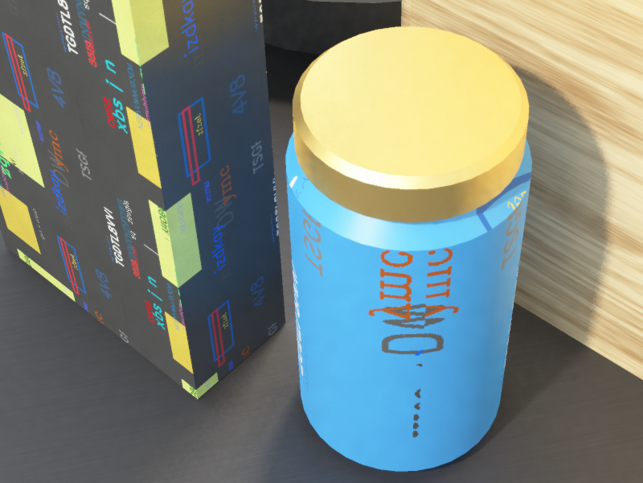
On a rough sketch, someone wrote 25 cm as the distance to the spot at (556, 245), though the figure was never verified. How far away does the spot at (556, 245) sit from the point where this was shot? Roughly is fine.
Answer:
It's 38 cm away.
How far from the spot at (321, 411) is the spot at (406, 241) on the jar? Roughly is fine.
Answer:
About 9 cm, straight-line.
